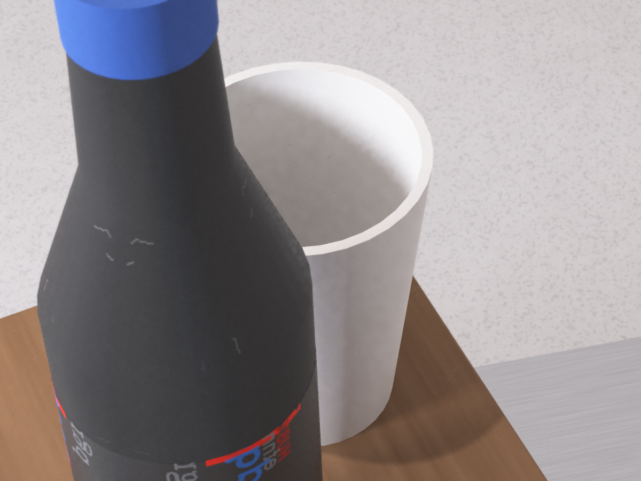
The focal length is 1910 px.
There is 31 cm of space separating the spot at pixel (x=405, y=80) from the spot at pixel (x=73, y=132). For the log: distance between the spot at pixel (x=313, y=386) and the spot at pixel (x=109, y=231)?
about 7 cm
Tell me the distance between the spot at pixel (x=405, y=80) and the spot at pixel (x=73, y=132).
31 cm
